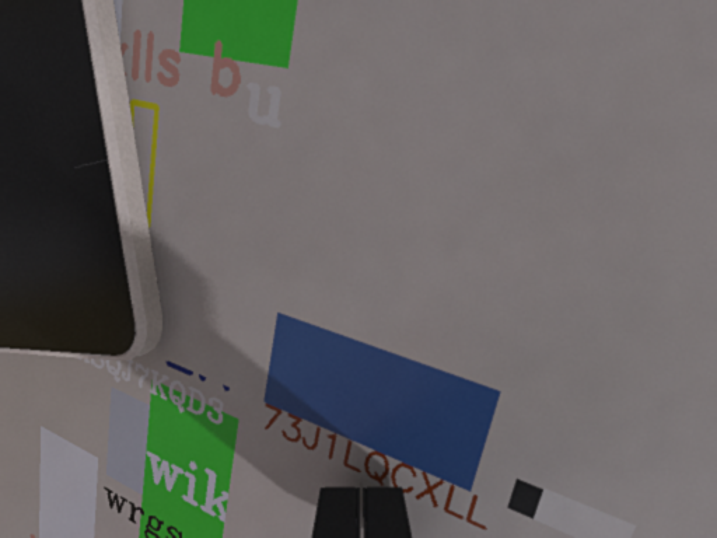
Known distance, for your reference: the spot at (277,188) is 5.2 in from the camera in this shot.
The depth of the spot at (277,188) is 5.2 in.
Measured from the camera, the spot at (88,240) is 5.9 in away.
